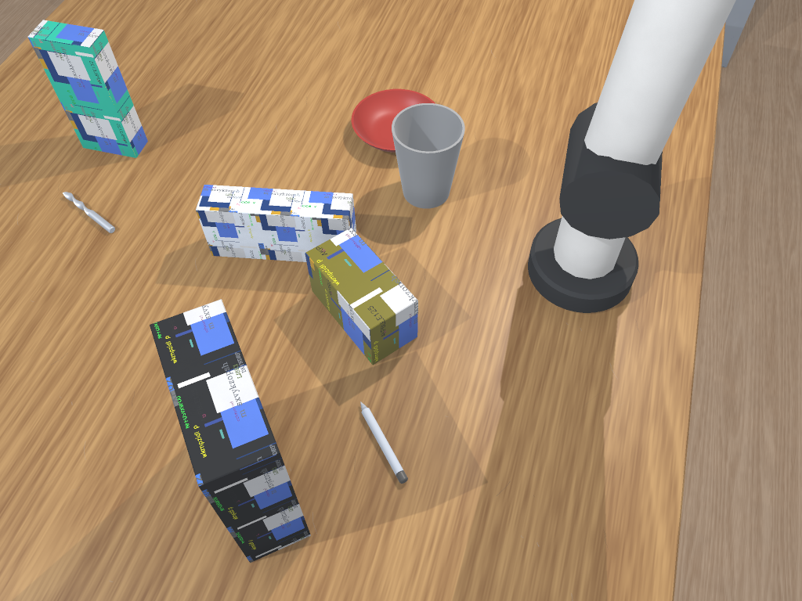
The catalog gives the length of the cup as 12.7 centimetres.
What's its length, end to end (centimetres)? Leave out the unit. 12.7
